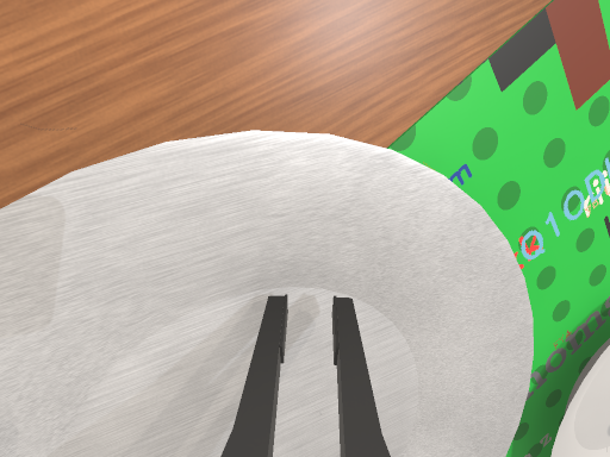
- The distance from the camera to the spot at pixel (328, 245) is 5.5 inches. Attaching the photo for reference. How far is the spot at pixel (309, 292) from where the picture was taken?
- 6 inches.
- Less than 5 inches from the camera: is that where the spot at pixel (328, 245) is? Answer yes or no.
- No.
